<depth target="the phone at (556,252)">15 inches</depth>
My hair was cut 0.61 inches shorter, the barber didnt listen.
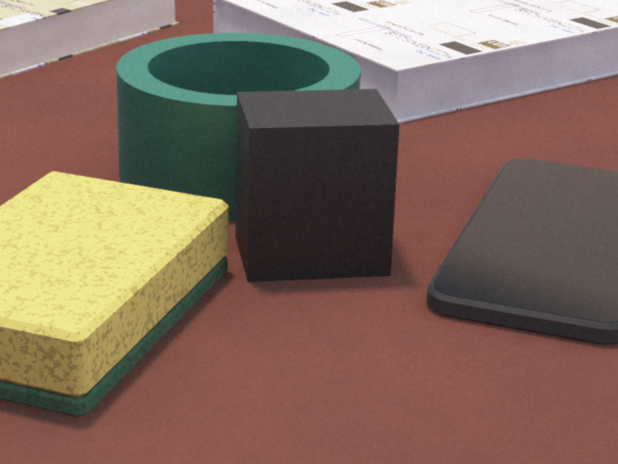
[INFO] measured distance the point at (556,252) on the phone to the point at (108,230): 4.7 inches
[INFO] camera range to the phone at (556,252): 15 inches
